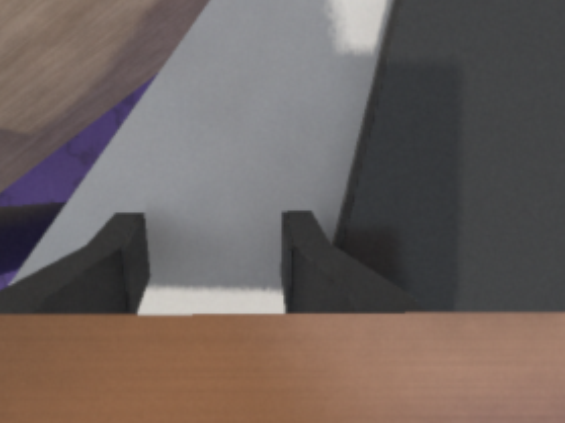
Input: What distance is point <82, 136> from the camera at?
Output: 102.4 centimeters
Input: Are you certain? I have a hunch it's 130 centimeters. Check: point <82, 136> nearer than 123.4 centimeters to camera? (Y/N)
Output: Y
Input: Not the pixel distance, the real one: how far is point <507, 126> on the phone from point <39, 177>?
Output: 106.1 centimeters
